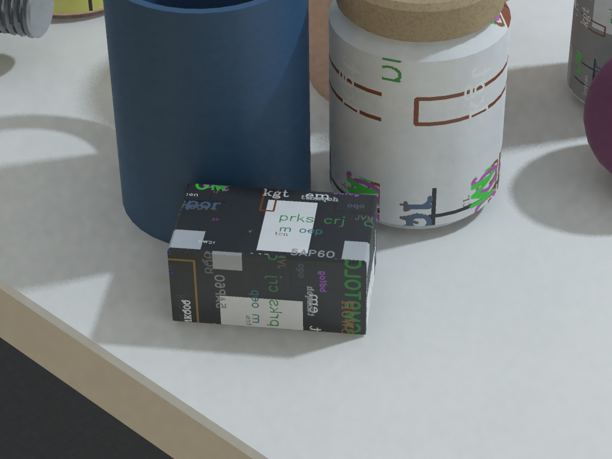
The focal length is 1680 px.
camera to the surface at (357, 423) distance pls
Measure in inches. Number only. 21.3
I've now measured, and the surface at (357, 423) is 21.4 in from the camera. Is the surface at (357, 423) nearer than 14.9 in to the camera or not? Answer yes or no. no
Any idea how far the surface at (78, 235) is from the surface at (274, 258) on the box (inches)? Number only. 3.8
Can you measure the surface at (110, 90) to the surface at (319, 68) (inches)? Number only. 3.5
